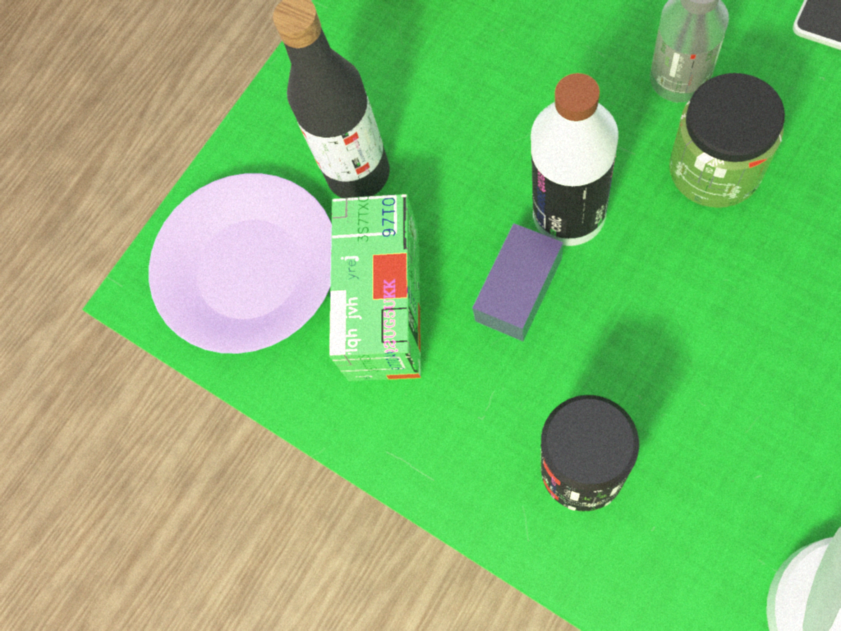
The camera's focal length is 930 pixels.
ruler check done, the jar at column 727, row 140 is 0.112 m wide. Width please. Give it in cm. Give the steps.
True size ≈ 11.2 cm (given)
So the width is 11.2 cm.
